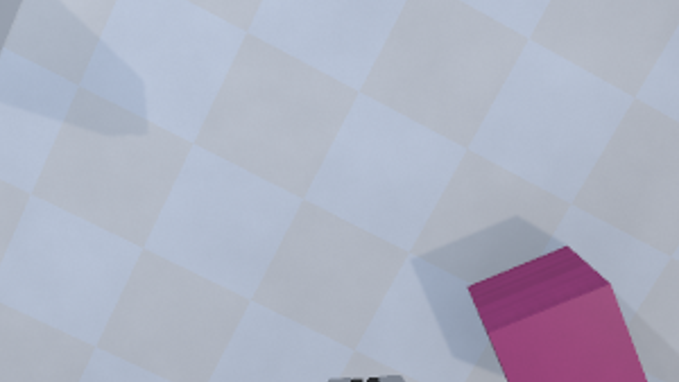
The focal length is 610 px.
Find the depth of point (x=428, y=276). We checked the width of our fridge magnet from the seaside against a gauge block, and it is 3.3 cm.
23.3 cm
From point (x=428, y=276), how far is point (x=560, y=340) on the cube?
5.7 cm
